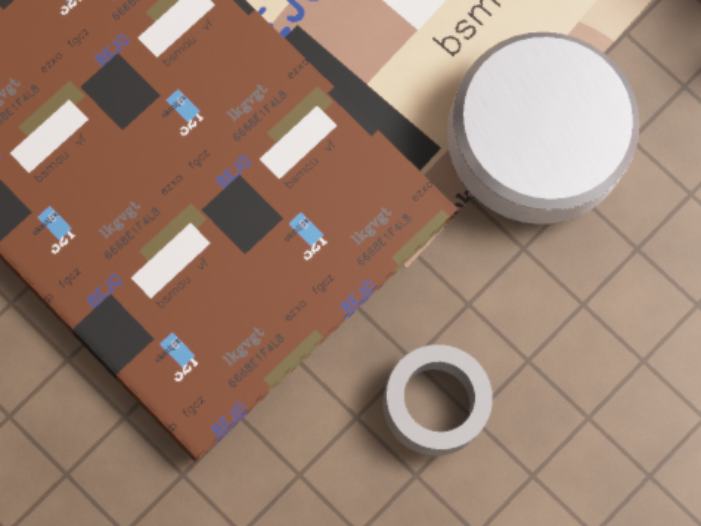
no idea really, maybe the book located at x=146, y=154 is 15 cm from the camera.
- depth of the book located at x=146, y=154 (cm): 111.9
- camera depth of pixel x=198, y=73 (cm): 113.1
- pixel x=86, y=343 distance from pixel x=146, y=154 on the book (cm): 9.3
